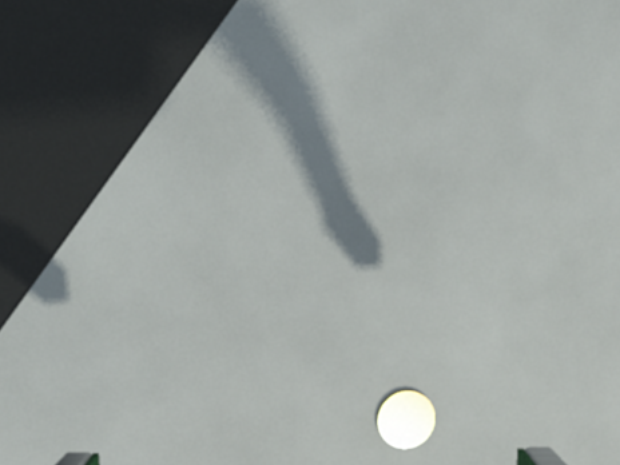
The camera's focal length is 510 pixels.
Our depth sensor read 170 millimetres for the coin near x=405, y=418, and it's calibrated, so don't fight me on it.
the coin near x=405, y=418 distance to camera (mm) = 170
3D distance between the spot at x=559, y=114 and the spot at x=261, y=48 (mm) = 101
